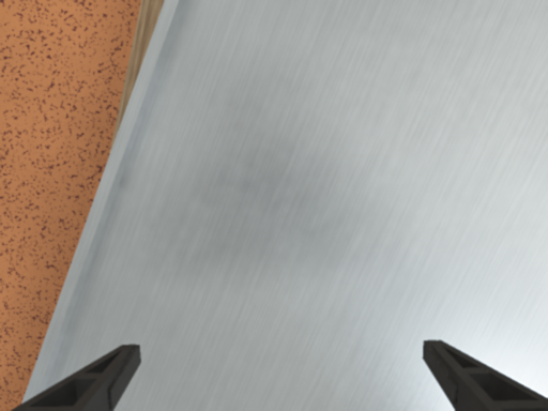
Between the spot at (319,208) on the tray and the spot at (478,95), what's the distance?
75 millimeters
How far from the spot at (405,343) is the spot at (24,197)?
Looks like 167 millimeters.
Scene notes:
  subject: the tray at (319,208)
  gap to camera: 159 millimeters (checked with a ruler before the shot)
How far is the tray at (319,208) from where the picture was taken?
The camera is 159 millimeters from the tray at (319,208).
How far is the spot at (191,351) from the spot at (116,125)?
It comes to 89 millimeters.
